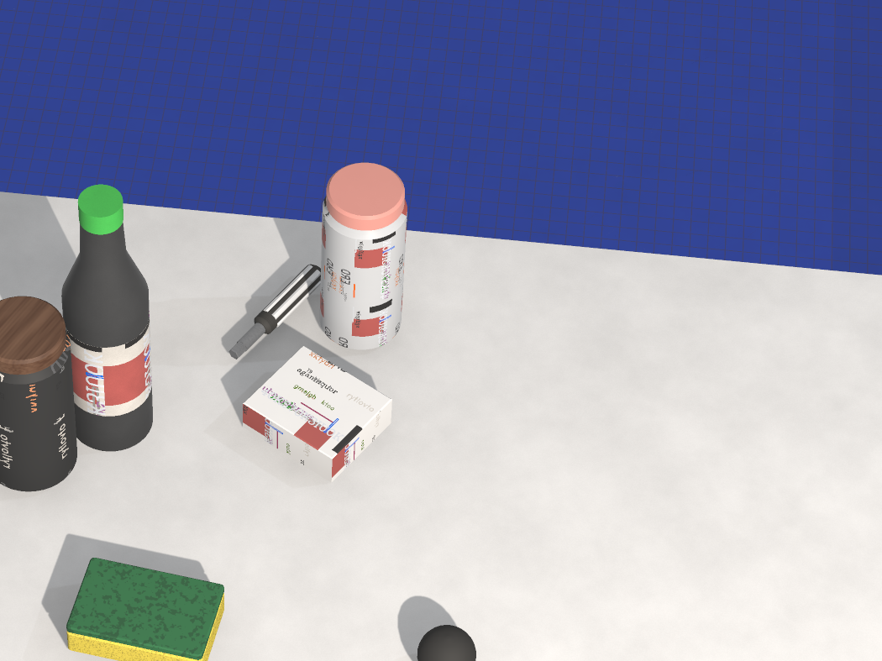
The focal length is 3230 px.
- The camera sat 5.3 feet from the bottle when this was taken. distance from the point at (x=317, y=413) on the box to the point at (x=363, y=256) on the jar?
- 0.3 feet
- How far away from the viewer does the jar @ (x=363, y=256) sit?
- 5.5 feet
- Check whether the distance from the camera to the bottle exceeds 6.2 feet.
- No
